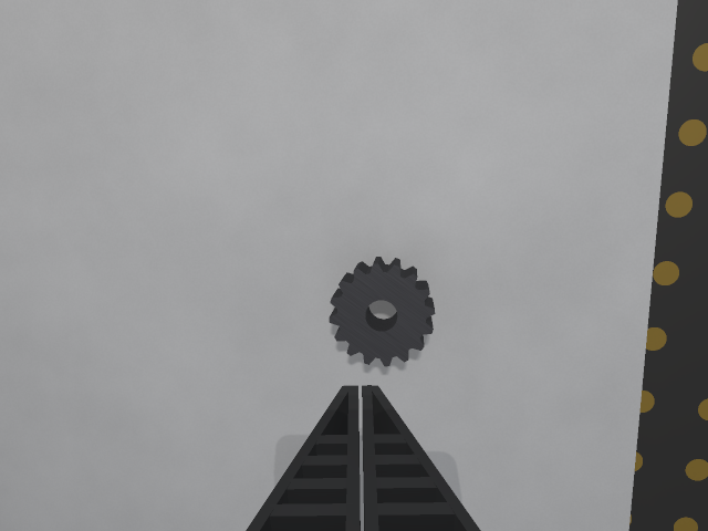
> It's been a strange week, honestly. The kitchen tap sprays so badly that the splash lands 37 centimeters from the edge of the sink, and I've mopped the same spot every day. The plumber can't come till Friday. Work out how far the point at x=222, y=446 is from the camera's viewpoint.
Approximately 22.6 centimeters.
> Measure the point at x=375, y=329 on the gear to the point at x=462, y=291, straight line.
My estimate is 3.9 centimeters.
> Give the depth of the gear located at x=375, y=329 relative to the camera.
Somewhere near 19.4 centimeters.
